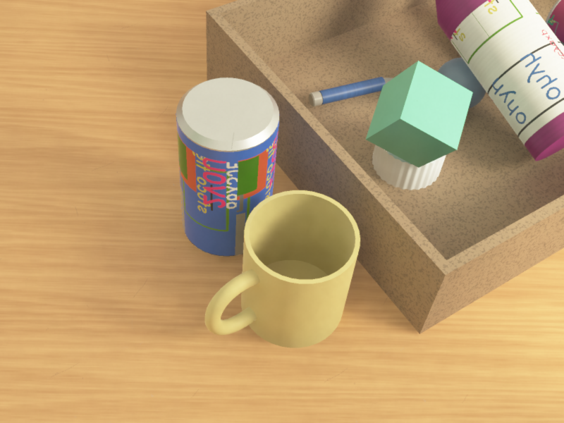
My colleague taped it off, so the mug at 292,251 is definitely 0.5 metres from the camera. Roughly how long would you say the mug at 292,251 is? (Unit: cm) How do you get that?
Distance from the camera = 50.0 cm (as stated)
Endpoints: (266, 341), (305, 190)
Size in the image = √((305 - 266)² + (341 - 190)²) = 156 px
Focal length ≈ 740 px
Physical size = distance from the camera · size in the image / focal length = 50.0 · 156 / 740 = 10.5 cm
